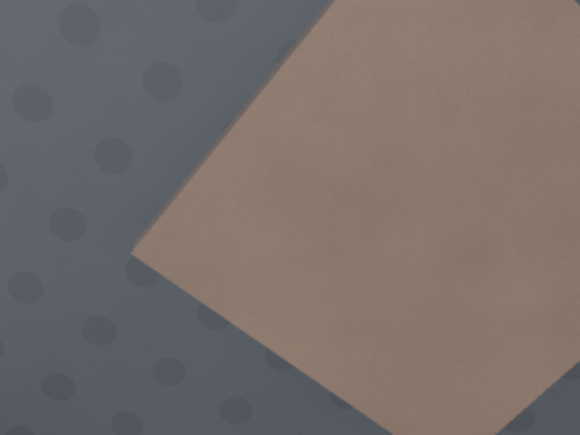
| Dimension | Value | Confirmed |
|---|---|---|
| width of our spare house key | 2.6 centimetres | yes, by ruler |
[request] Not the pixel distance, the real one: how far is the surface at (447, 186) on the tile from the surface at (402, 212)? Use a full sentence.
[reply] The Euclidean distance from the surface at (447, 186) on the tile to the surface at (402, 212) measures 1.1 centimetres.
